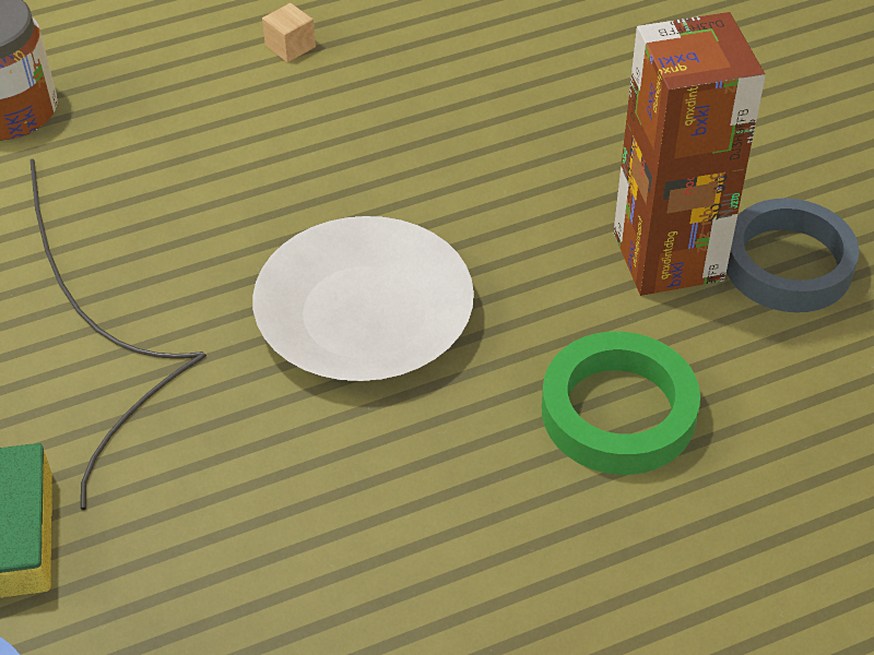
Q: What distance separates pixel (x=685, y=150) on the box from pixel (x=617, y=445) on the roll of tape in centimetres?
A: approx. 21 centimeters
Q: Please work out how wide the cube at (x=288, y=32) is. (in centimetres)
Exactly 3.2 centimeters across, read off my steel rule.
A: 3.2 centimeters
